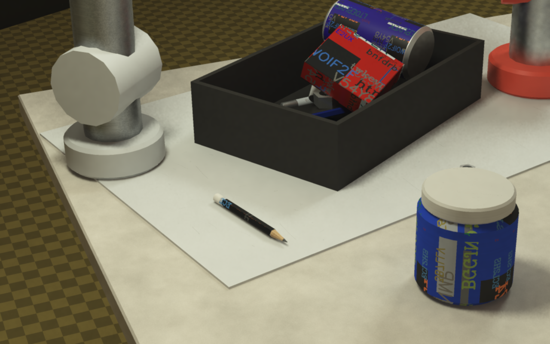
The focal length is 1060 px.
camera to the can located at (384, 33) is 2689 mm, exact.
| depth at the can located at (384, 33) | 2689 mm. |
